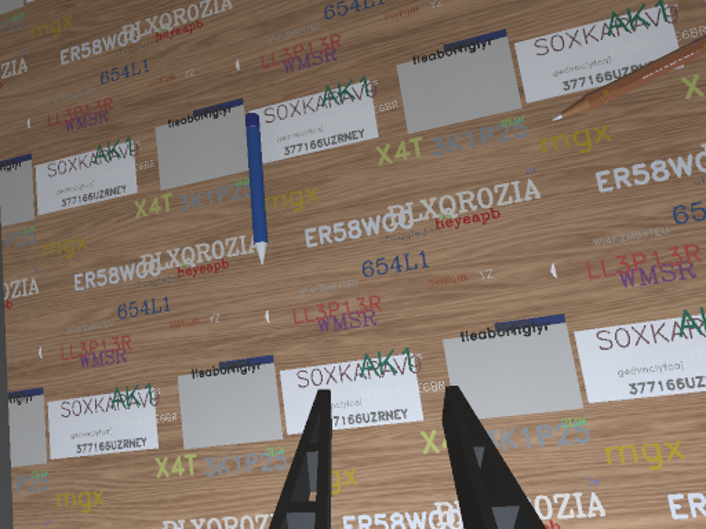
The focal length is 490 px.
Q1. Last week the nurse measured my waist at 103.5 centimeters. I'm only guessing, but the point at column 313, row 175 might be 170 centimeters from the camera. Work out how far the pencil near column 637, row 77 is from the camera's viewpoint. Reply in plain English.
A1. The camera is separated from the pencil near column 637, row 77 by 31 centimeters.

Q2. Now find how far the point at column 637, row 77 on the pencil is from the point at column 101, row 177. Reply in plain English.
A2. The Euclidean distance from the point at column 637, row 77 on the pencil to the point at column 101, row 177 measures 40.4 centimeters.

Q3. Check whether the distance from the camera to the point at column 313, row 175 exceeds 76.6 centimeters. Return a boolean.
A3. False

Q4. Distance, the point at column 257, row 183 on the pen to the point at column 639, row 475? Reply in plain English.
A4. The Euclidean distance from the point at column 257, row 183 on the pen to the point at column 639, row 475 measures 31.5 centimeters.

